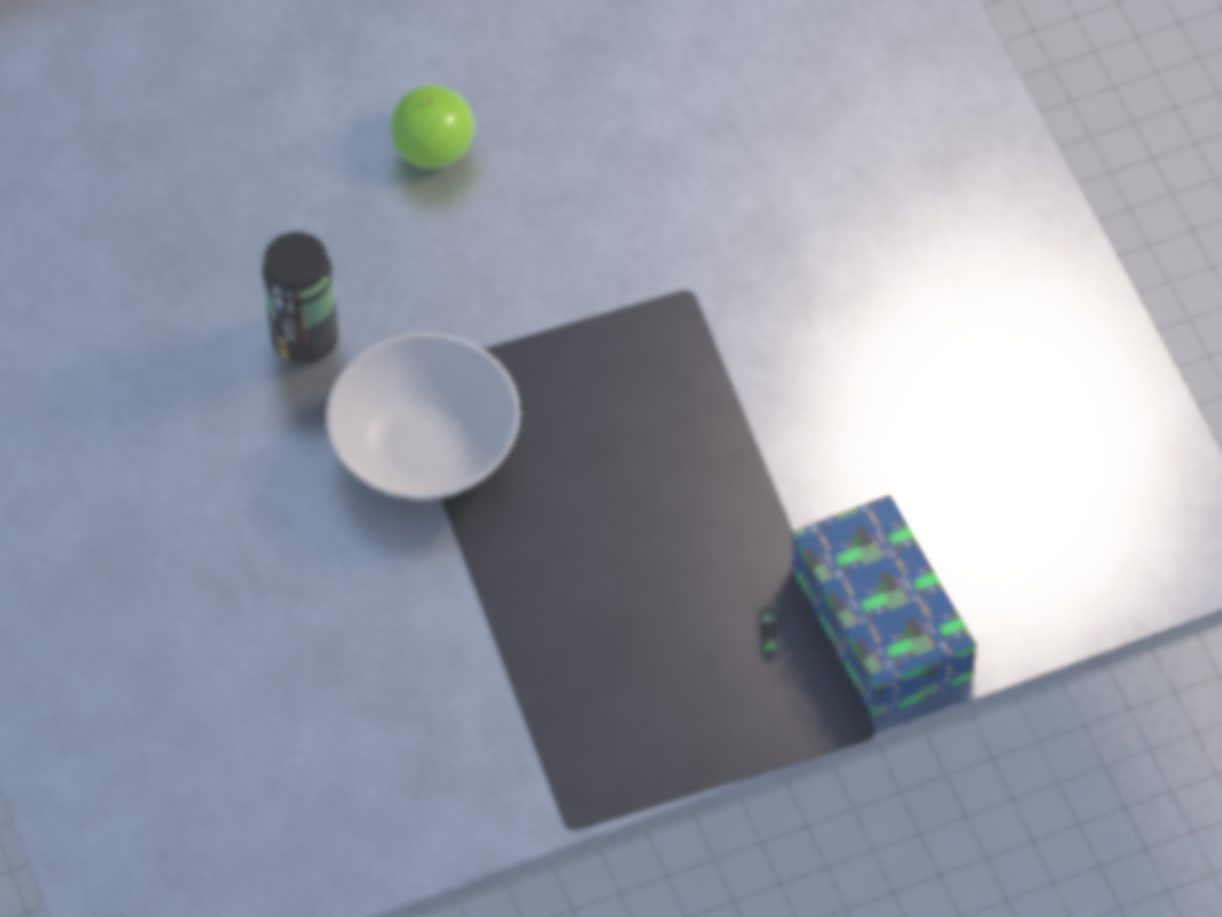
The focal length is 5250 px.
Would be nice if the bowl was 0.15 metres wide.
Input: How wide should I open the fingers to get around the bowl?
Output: 0.17 metres.
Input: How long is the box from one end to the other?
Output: 0.19 metres.
